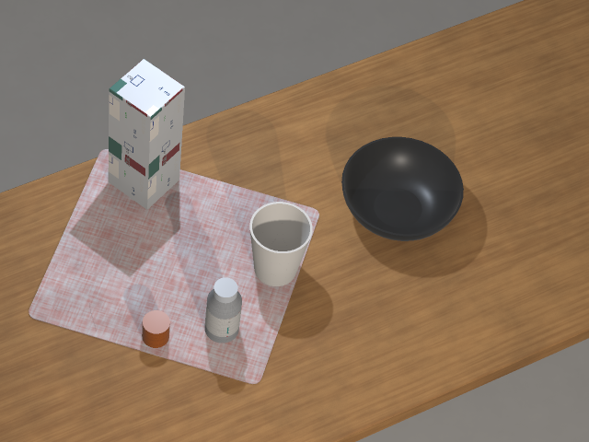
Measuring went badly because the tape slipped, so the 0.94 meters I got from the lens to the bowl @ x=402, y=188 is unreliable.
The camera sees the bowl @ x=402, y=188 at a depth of 2.64 meters.
